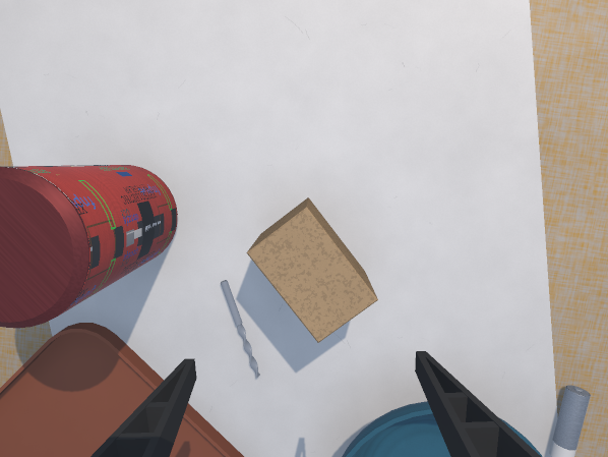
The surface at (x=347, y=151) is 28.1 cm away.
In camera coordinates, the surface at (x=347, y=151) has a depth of 28.1 cm.
